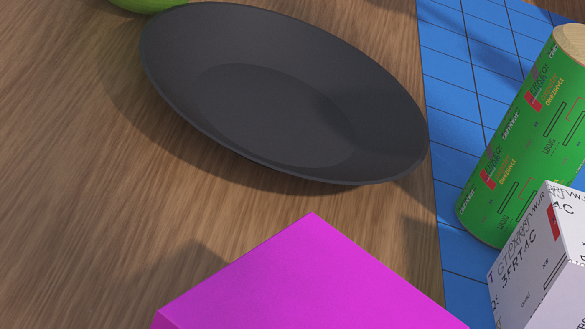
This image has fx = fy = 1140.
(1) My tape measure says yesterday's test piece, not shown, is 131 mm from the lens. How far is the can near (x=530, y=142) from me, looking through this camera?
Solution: approximately 633 mm
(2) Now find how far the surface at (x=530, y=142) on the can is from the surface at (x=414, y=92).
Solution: approximately 180 mm
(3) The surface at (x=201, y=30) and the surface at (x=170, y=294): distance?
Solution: approximately 238 mm
